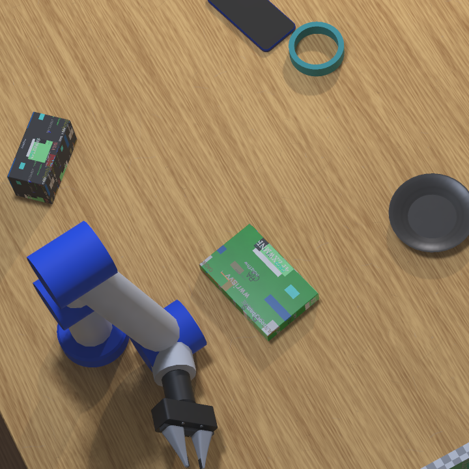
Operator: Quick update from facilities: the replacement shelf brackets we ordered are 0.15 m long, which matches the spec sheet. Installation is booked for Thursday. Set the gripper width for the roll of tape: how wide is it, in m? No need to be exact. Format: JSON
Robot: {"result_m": 0.1}
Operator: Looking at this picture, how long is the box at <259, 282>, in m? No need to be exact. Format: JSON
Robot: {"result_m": 0.2}
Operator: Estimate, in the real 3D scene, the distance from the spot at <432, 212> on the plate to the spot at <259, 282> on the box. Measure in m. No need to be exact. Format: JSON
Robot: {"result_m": 0.3}
